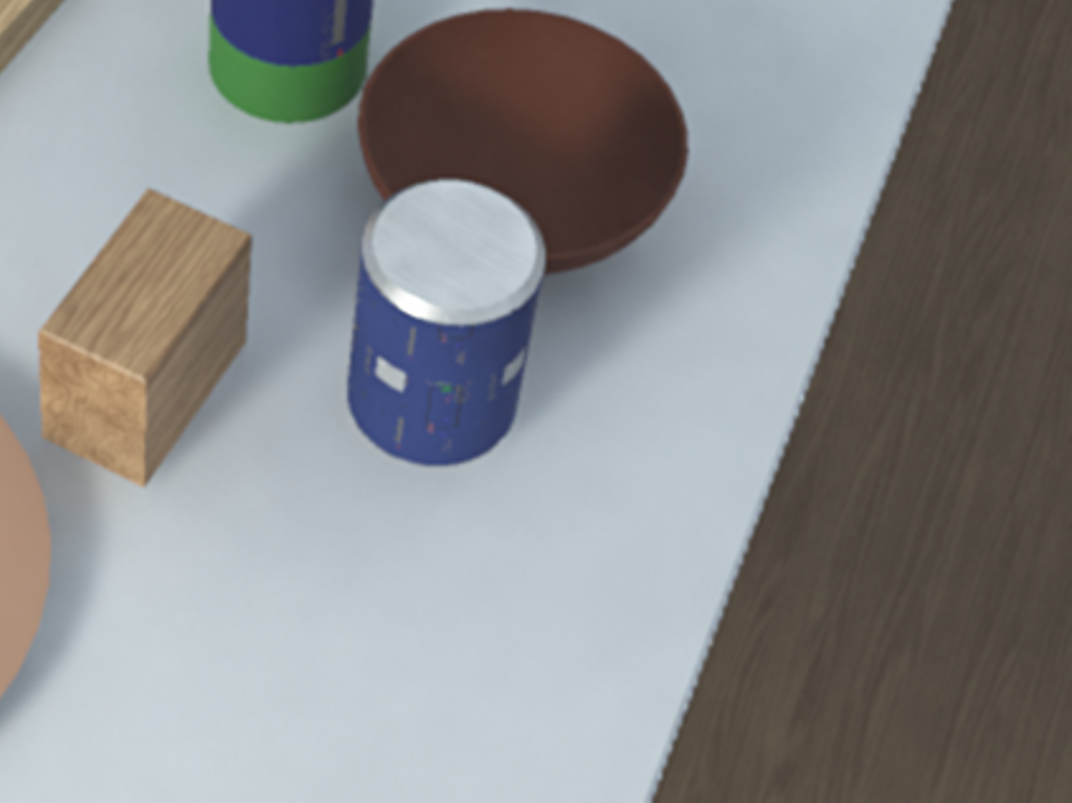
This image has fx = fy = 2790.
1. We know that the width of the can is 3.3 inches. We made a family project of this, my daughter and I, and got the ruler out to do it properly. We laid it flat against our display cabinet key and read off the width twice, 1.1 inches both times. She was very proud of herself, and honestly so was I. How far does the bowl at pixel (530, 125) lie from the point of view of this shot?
The depth is 60.9 inches.
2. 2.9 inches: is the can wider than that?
yes
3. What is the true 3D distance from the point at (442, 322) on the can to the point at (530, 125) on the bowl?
I get 10.4 inches.
